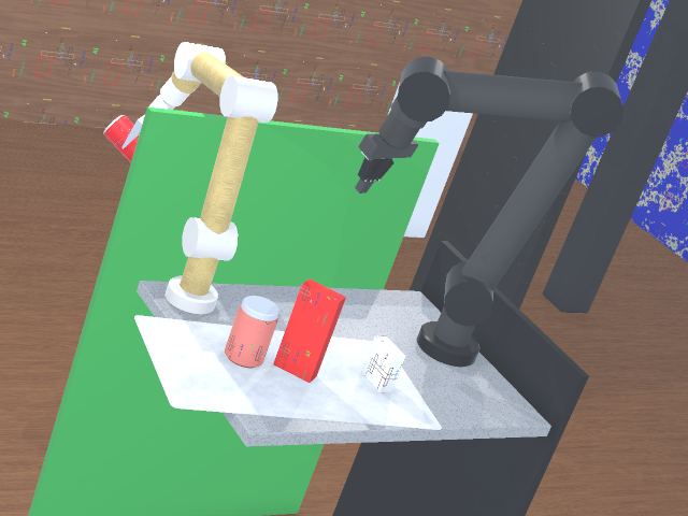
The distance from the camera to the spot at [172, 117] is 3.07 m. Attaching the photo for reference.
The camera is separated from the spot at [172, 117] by 3.07 m.
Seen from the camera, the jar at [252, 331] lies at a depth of 2.84 m.
